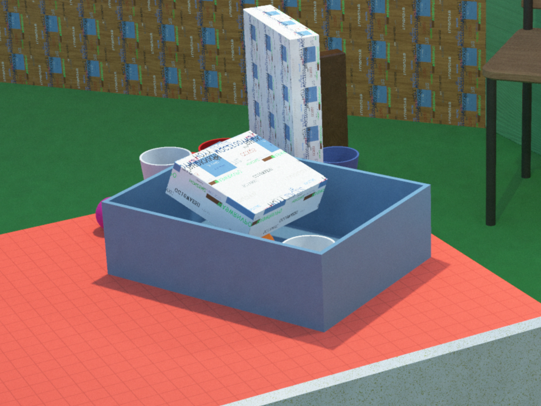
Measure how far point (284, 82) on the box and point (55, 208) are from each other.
241 cm
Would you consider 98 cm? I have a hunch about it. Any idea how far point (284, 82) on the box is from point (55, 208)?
241 cm
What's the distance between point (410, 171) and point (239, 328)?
281 cm
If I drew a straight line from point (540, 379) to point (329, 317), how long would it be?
64 cm
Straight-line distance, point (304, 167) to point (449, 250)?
26 cm
